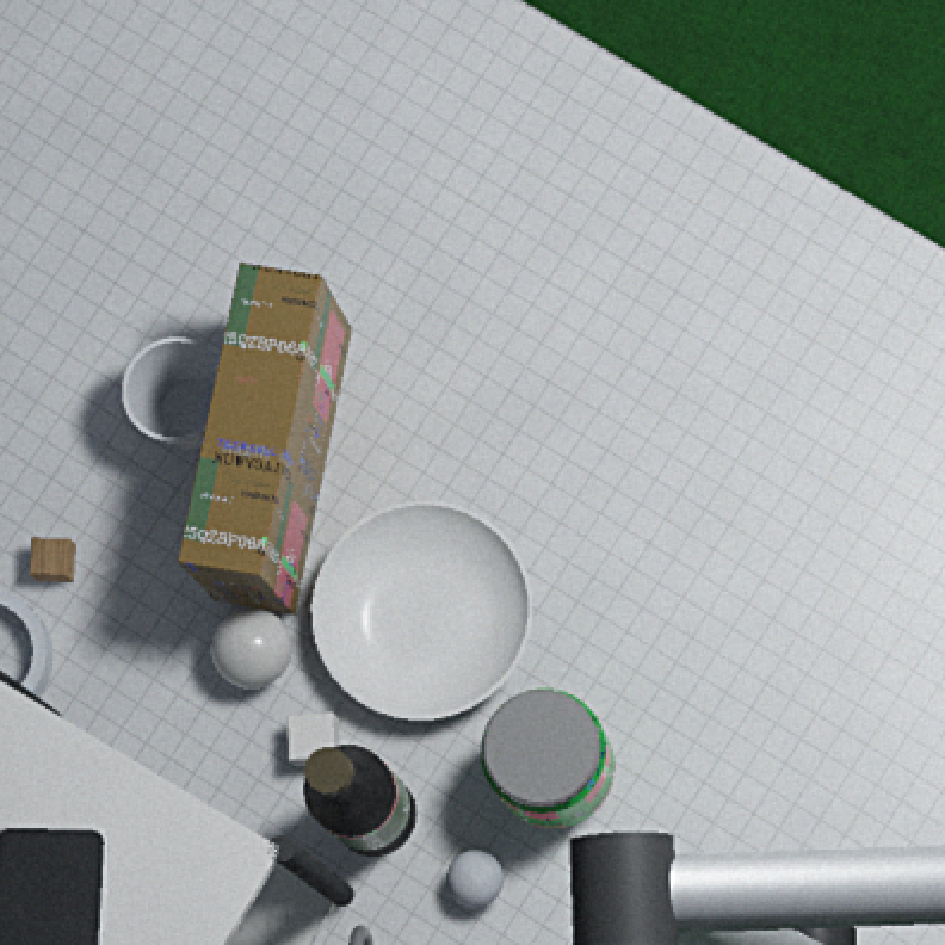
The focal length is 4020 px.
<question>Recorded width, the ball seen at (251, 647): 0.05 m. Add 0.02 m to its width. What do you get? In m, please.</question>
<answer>0.07 m.</answer>
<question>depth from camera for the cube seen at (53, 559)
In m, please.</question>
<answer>2.69 m.</answer>
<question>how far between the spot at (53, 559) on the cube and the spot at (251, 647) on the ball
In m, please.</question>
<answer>0.16 m.</answer>
